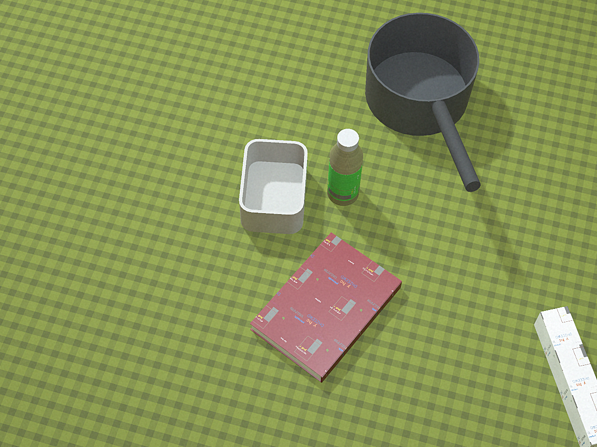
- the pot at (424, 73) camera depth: 1.72 m.
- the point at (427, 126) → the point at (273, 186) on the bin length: 0.26 m.
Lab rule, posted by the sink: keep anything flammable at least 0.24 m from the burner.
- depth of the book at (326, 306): 1.5 m.
